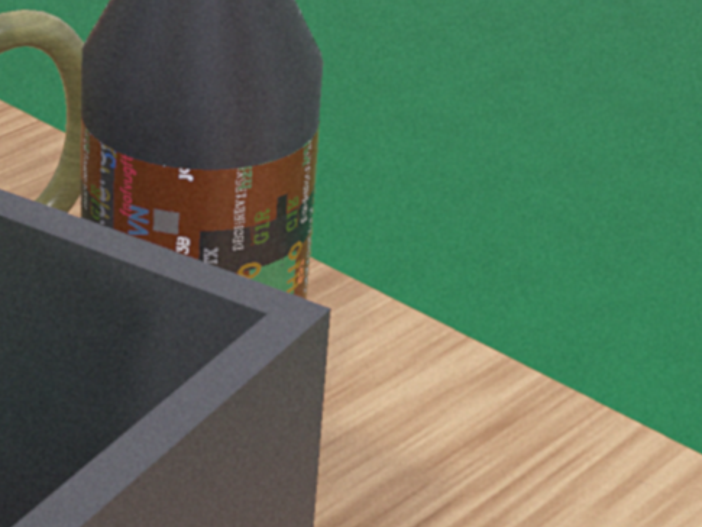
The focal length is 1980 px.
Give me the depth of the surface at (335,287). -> Approximately 59.8 centimetres.
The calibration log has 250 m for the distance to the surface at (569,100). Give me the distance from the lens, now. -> It looks closer to 250.2 centimetres, so I'd double-check that 250 m.
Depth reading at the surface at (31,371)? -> Approximately 39.5 centimetres.
